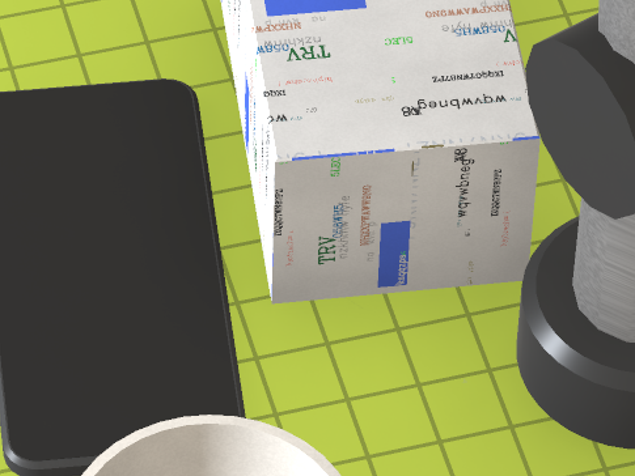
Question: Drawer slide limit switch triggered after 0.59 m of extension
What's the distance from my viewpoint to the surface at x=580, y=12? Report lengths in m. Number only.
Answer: 1.44

